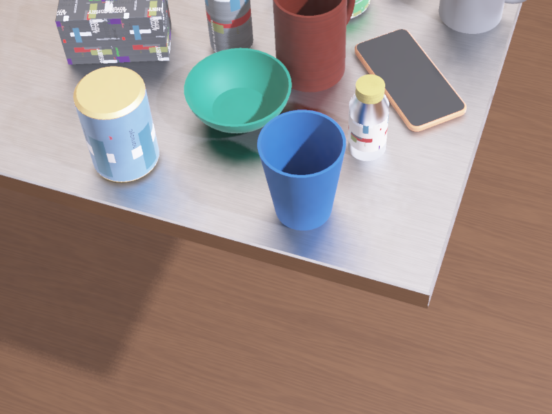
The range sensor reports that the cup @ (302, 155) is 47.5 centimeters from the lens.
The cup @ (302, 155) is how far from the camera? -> That's 47.5 centimeters.
